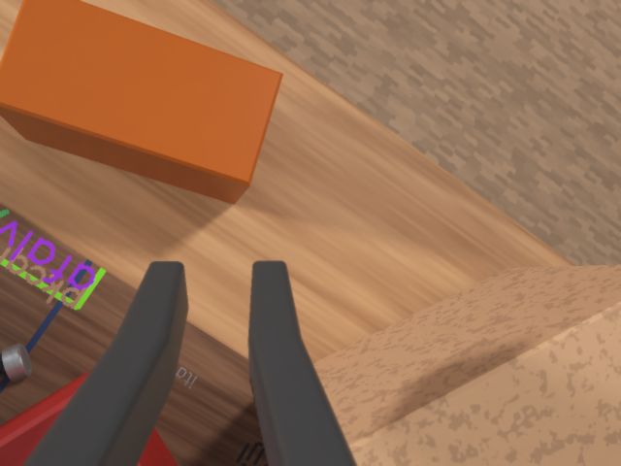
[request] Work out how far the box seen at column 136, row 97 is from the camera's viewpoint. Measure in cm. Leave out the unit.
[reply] 14.3
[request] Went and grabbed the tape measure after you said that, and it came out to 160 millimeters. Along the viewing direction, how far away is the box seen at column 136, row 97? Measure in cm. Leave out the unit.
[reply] 16
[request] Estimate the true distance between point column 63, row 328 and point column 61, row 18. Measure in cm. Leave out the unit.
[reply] 9.4
